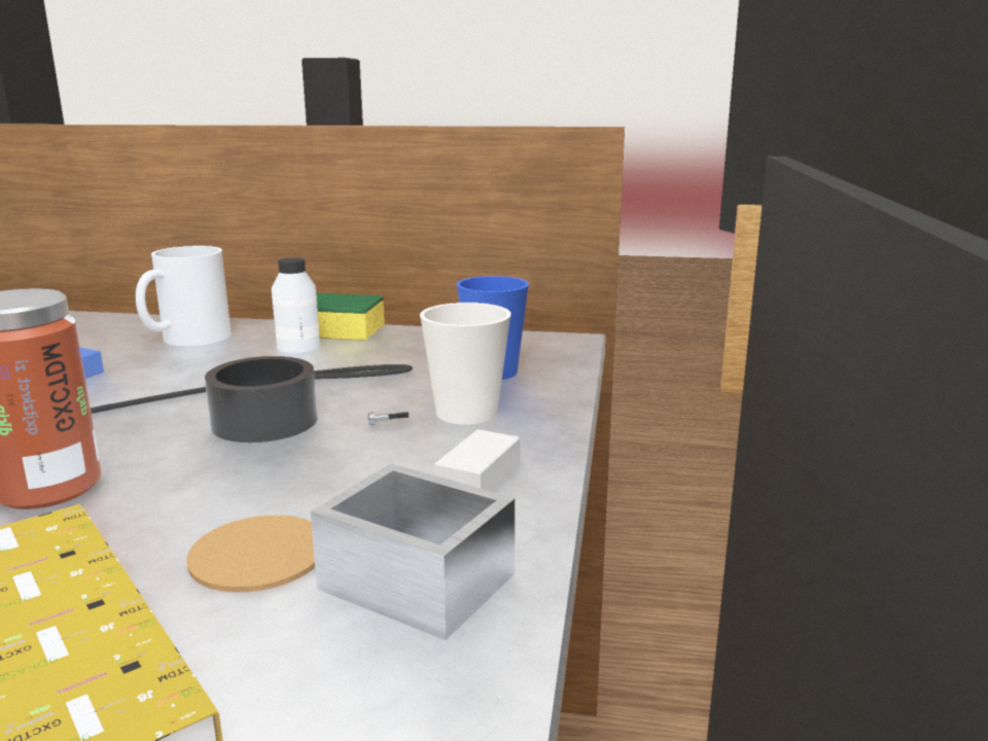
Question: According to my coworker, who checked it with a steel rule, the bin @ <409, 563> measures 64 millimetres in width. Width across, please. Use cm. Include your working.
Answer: Real span = 6.4 cm (as stated)
No estimate is needed, so the answer is 6.4 cm.
